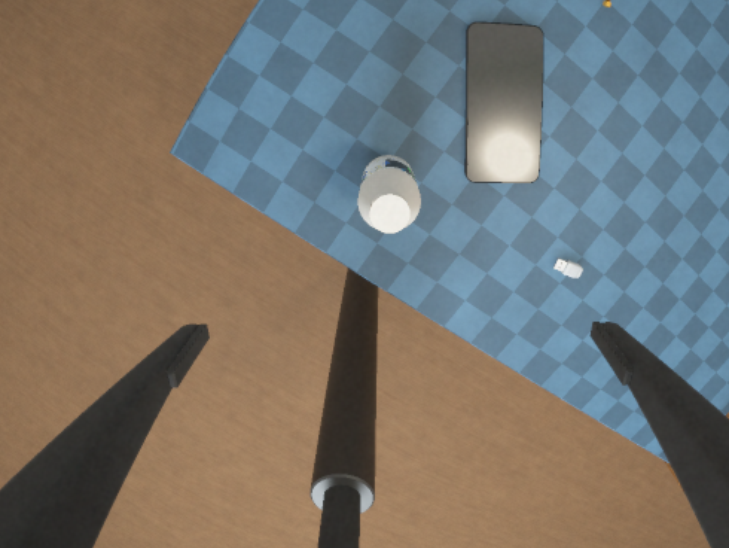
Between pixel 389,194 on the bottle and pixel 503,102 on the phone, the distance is 7 in.
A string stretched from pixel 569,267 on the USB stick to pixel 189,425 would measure 62 in.
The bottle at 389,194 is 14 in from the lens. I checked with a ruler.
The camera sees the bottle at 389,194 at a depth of 14 in.
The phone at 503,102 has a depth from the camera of 17 in.
